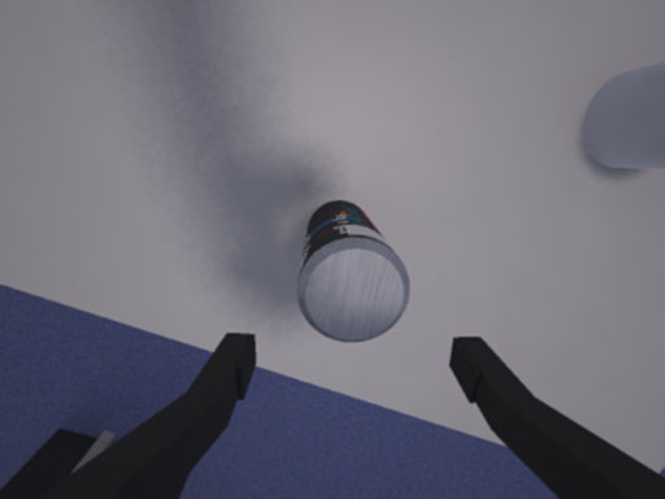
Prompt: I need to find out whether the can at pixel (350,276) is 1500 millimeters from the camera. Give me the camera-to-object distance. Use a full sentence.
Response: Seen from the camera, the can at pixel (350,276) lies at a depth of 145 millimeters.

